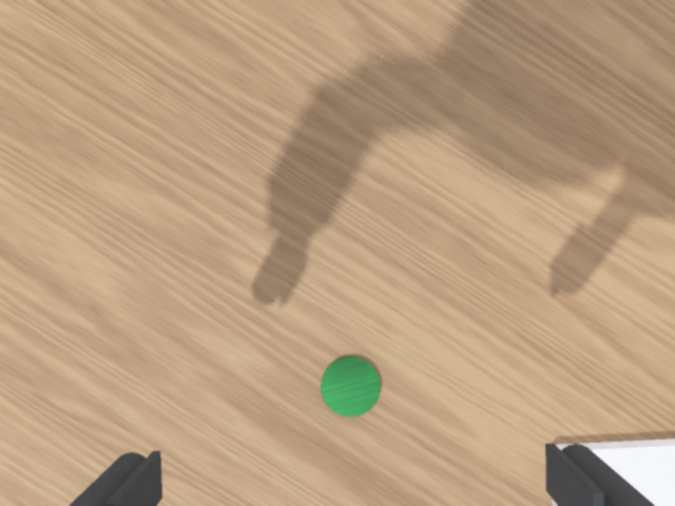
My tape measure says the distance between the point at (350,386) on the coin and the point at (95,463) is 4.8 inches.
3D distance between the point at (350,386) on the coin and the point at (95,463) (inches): 4.8
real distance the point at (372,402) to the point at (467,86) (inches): 5.8
